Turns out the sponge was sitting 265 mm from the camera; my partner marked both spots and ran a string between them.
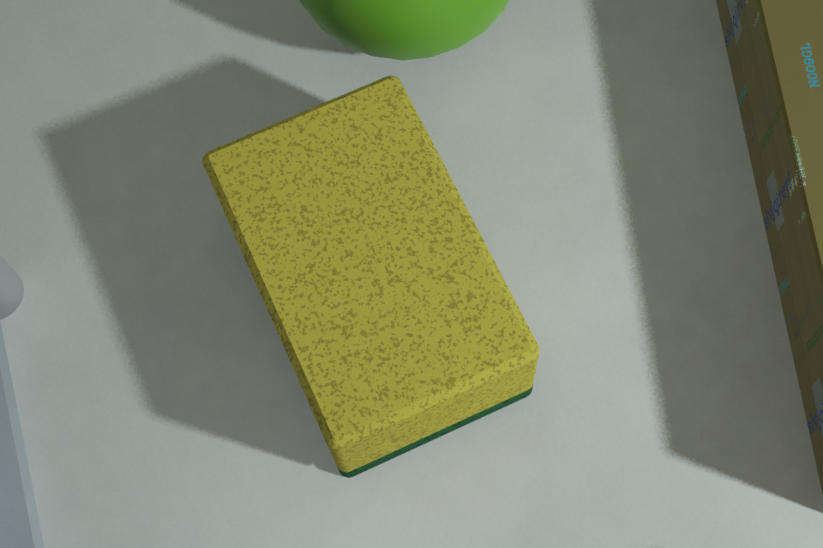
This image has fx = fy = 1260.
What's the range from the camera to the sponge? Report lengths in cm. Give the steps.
Distance = 26.5 cm (given)
No estimate is needed, so the answer is 26.5 cm.
